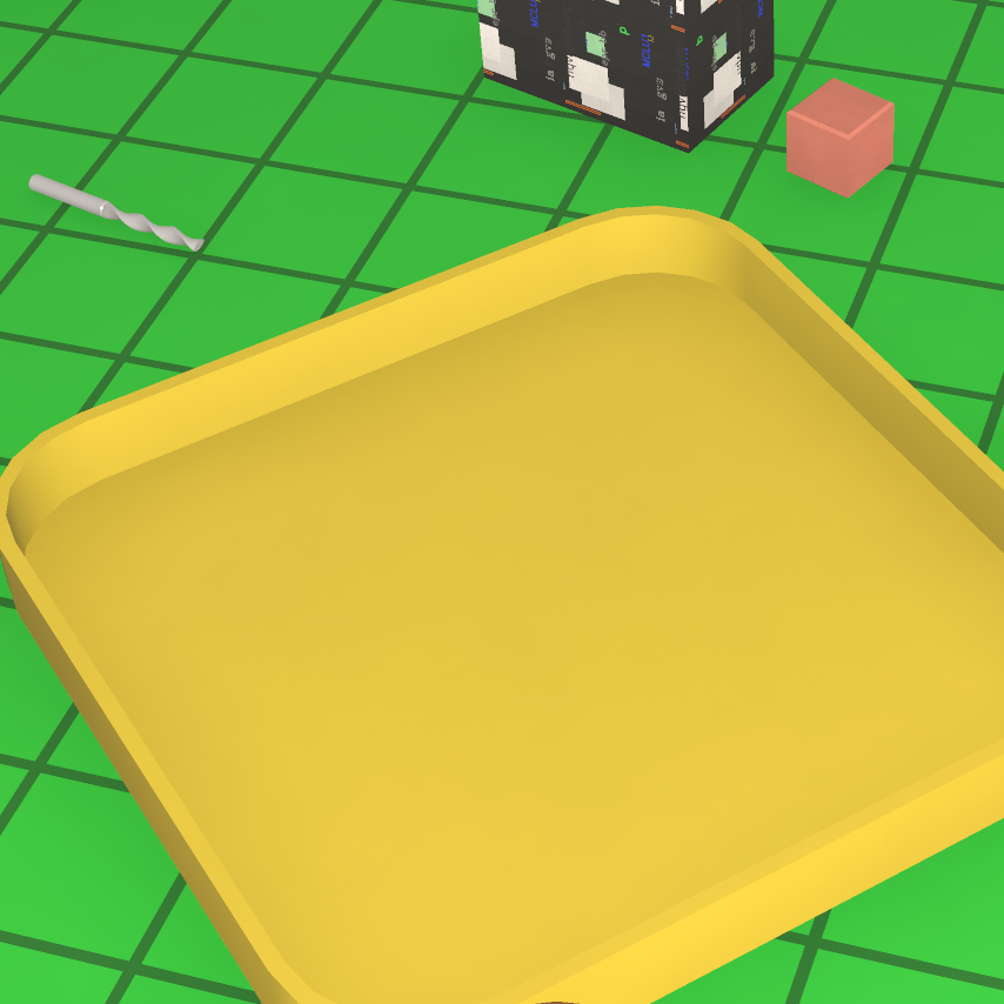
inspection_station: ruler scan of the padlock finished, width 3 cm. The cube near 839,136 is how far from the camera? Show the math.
Physical span ≈ 4.4 cm
Opposite edges: (786, 114), (892, 160)
Span in pixels = √((892 − 786)² + (160 − 114)²) = 116 px
Focal length ≈ 2700 px
Depth = focal length × physical span / span in pixels = 2700 × 4.4 / 116 = 102.4 cm
